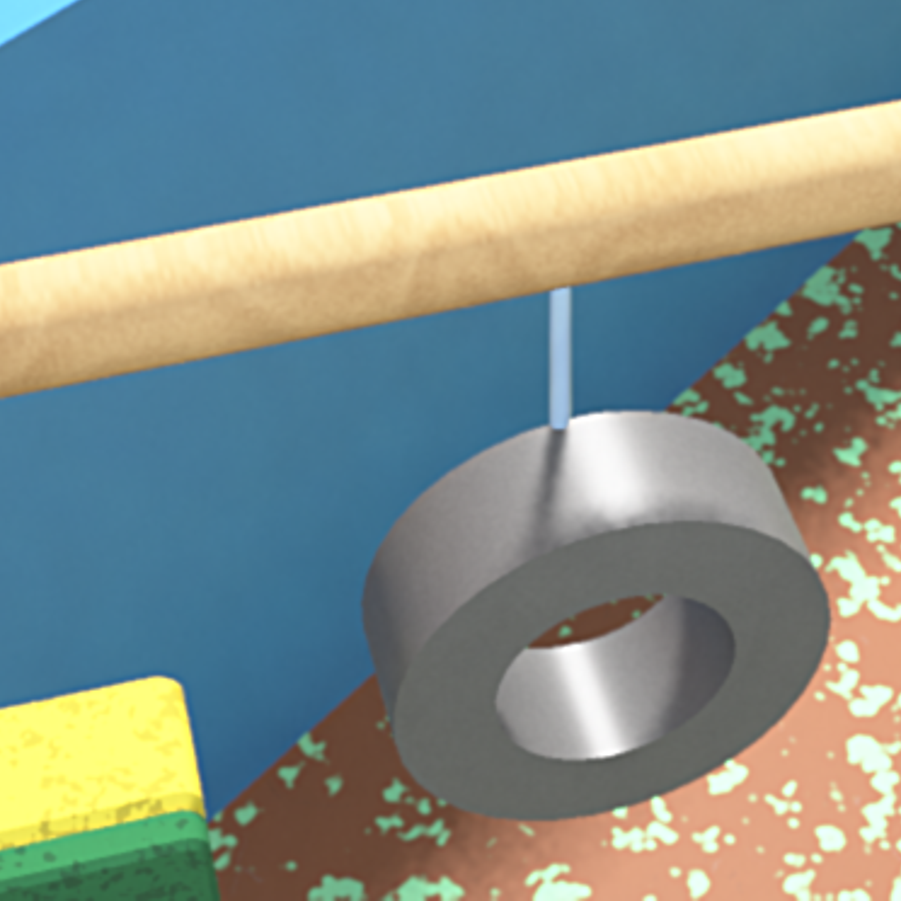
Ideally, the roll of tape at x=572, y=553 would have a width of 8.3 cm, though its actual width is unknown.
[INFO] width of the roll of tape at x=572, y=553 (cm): 5.5
